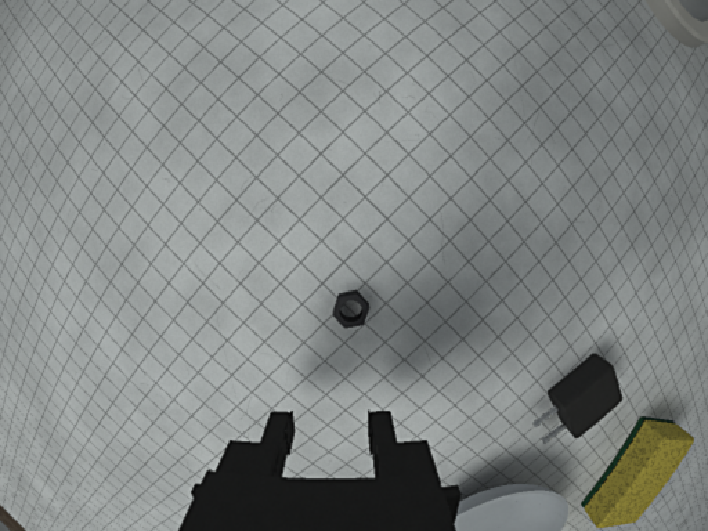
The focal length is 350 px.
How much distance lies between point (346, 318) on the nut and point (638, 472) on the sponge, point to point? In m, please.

0.259

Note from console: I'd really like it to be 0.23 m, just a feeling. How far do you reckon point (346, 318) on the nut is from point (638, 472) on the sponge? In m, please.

0.259

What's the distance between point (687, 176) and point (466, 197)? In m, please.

0.185

